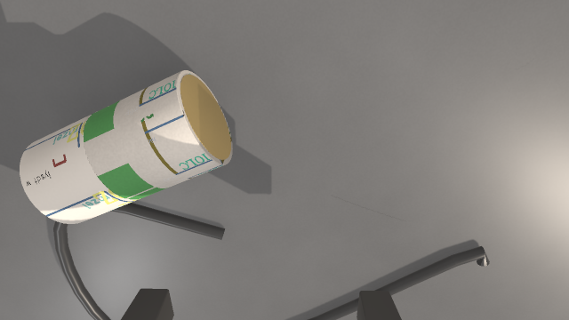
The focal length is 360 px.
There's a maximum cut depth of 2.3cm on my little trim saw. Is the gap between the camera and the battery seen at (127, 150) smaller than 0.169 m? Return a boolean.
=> true
